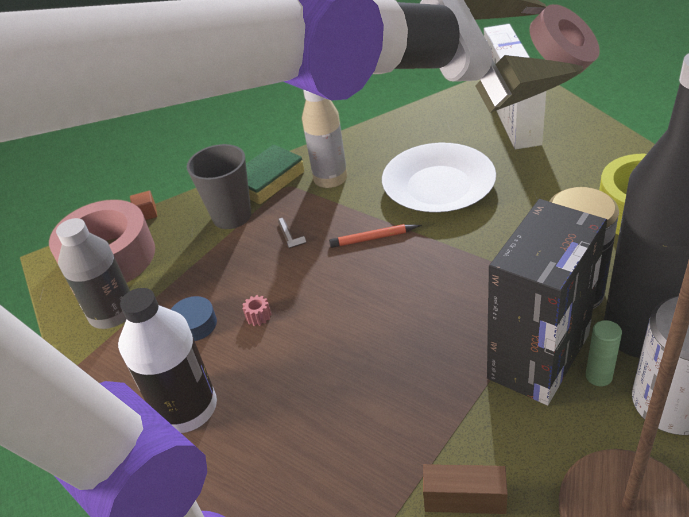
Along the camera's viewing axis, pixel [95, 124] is 304.4 cm out.
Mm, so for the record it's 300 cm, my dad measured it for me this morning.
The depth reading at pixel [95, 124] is 300 cm.
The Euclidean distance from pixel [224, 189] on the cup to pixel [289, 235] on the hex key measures 9.5 cm.
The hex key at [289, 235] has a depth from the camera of 89.3 cm.
